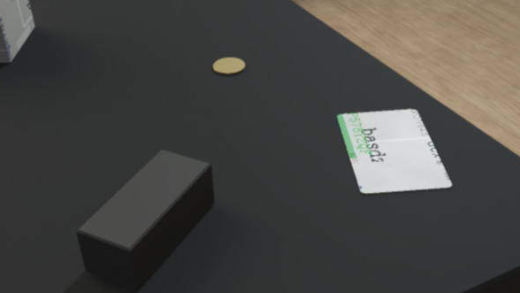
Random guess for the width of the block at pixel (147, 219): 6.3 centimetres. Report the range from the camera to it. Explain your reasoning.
Actual span ≈ 4.3 cm
Opposite edges: (118, 191), (178, 244)
Apparent span = √((178 - 118)² + (244 - 191)²) = 80 px
Focal length ≈ 740 px
Distance = focal length × actual span / apparent span = 740 × 4.3 / 80 = 39.8 cm
